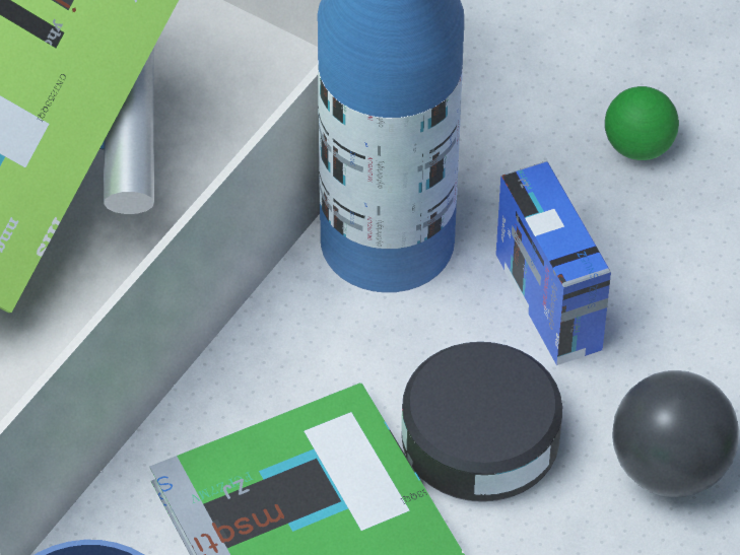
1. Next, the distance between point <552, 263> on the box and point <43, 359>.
28 cm
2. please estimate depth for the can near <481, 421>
158 cm
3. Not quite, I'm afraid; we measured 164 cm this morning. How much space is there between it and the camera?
164 cm
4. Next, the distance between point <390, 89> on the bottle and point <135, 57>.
16 cm
